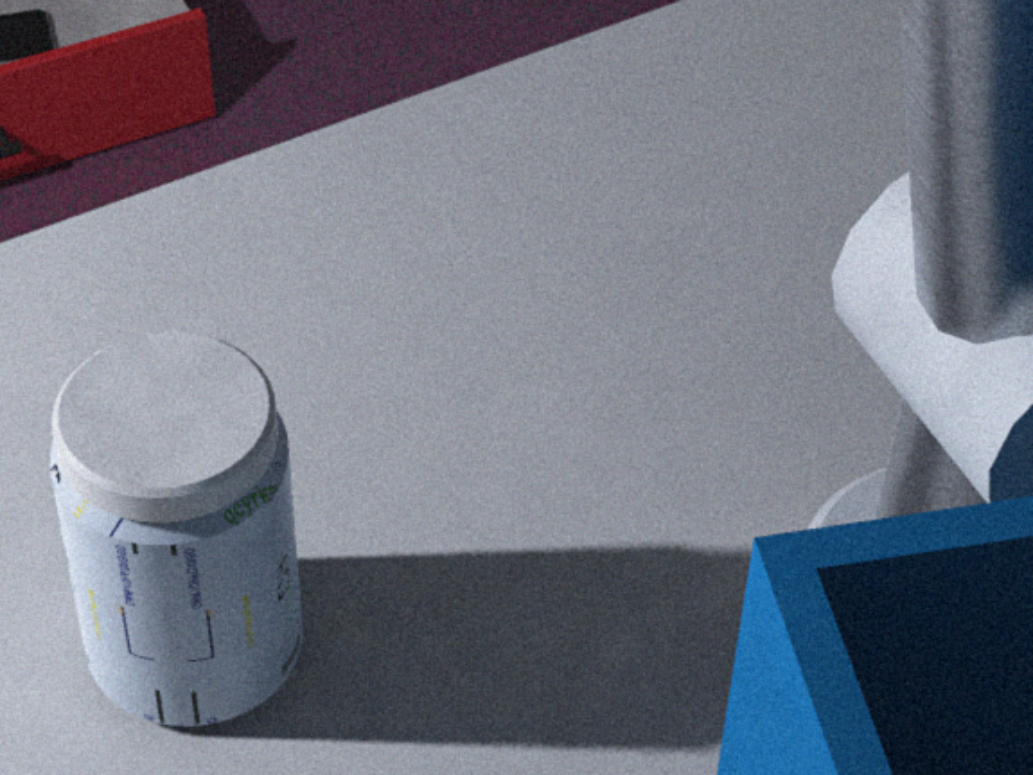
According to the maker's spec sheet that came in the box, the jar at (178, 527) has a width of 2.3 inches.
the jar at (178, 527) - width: 2.3 inches
